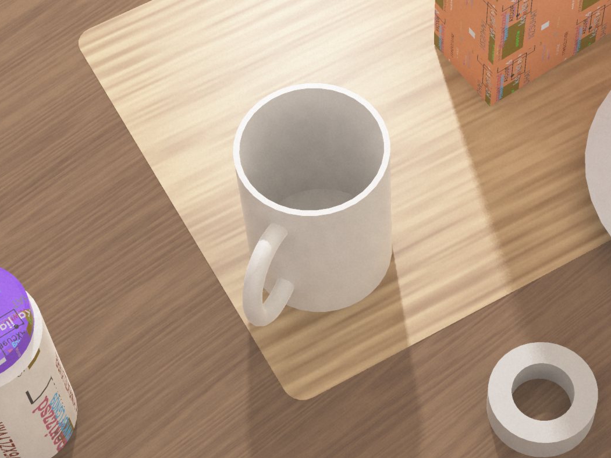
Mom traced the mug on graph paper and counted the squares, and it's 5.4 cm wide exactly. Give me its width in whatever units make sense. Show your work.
Actual size = 5.4 cm, as given
So the width is 5.4 cm.
